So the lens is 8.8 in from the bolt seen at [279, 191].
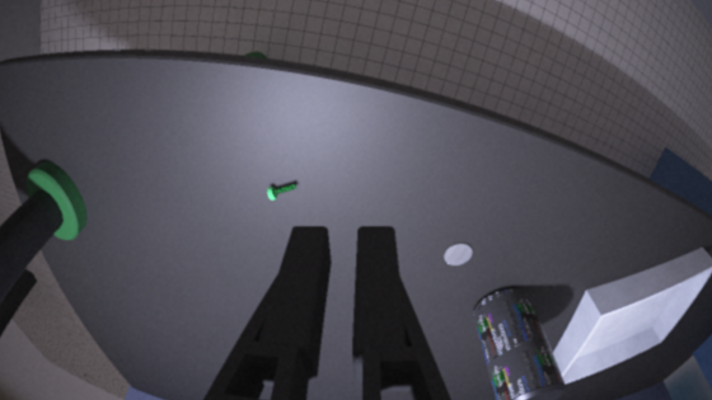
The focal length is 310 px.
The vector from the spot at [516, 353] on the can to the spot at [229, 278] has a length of 10.9 in.
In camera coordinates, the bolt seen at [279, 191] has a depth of 8.8 in.
